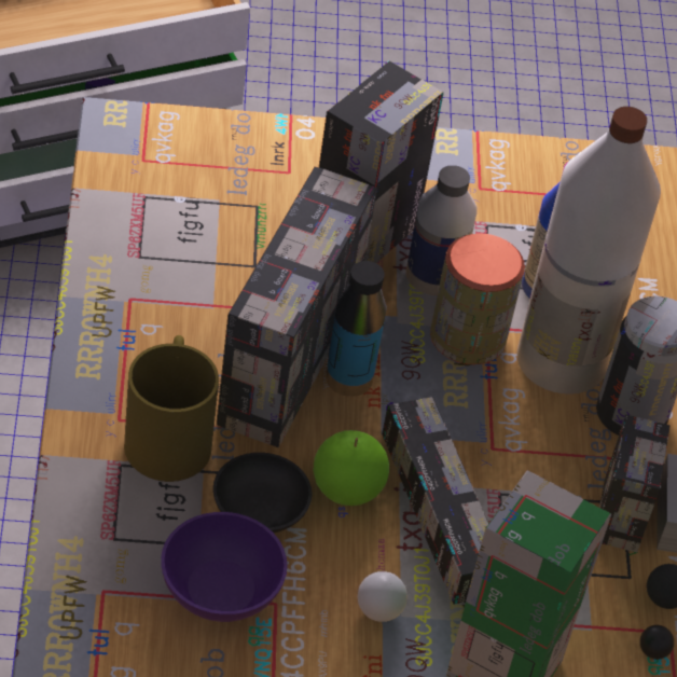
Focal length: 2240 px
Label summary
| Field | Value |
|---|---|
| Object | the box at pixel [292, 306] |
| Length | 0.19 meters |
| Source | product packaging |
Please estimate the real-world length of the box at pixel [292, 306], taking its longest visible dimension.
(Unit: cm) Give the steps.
Real size ≈ 19.0 cm, as given
There's nothing to calculate: the length is 19.0 cm.
